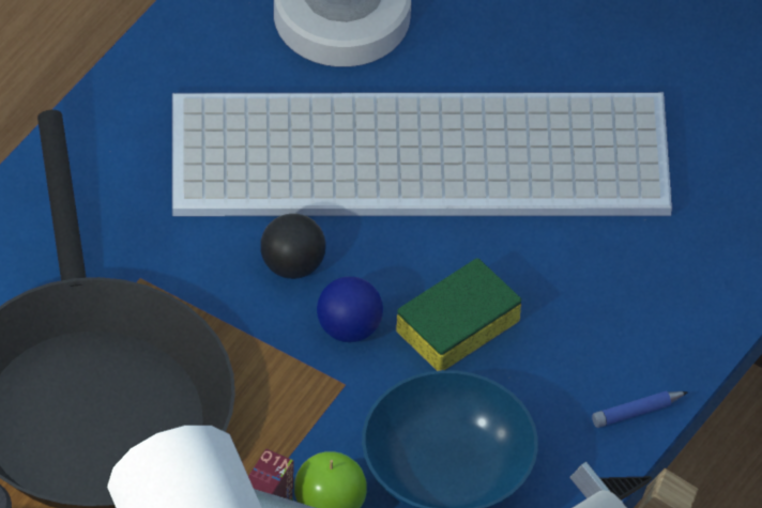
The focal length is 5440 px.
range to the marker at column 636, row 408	4.61 m
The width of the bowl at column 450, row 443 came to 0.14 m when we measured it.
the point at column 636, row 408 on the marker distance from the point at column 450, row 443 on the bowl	0.17 m
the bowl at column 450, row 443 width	0.14 m
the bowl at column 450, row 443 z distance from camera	4.77 m
